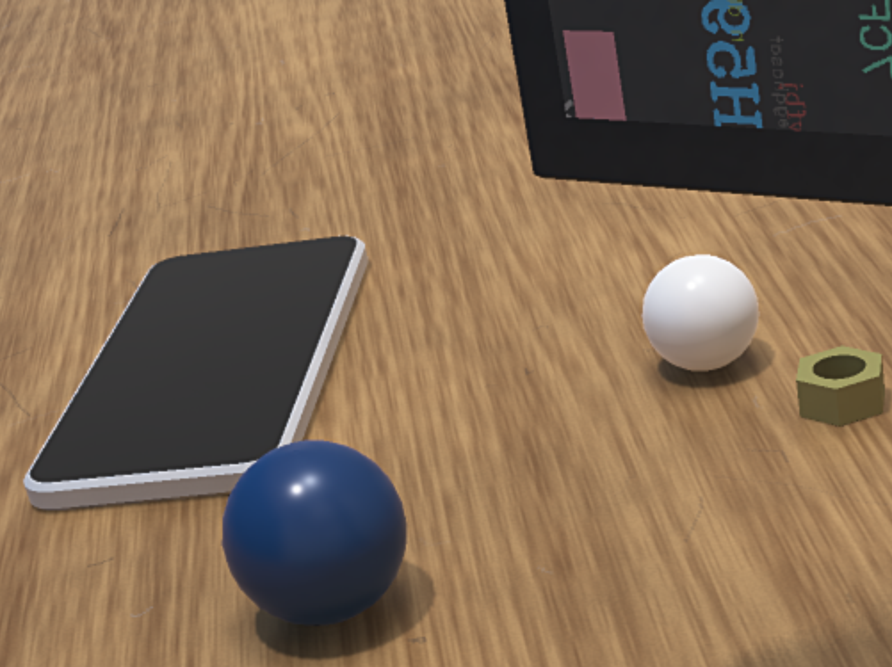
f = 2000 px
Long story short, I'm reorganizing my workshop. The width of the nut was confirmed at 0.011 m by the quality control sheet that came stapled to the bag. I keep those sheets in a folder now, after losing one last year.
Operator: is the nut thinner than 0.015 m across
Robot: yes
